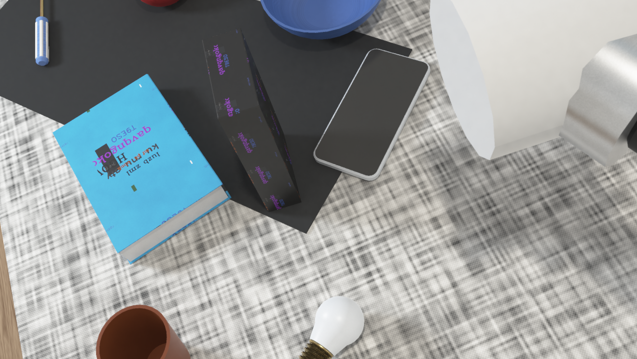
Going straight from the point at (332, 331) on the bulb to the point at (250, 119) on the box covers 195 millimeters.
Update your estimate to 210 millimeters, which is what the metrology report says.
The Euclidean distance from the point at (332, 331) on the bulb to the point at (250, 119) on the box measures 210 millimeters.
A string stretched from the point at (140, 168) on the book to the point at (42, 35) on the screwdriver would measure 291 millimeters.
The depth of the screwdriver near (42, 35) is 926 millimeters.
